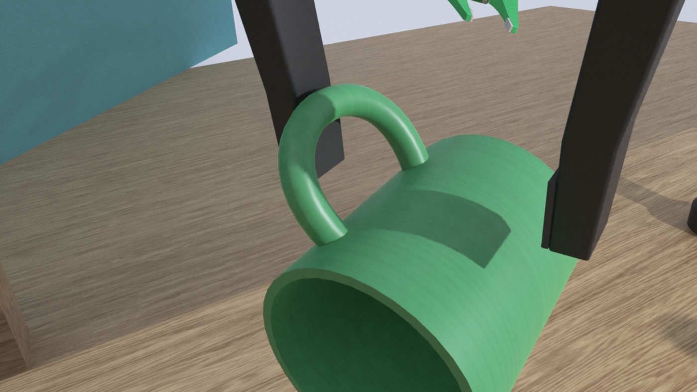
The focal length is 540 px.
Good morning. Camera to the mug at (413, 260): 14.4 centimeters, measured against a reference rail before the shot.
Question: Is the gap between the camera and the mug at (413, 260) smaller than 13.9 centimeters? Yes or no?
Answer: no

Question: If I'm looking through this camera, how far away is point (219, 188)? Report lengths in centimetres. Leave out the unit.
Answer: 244.9

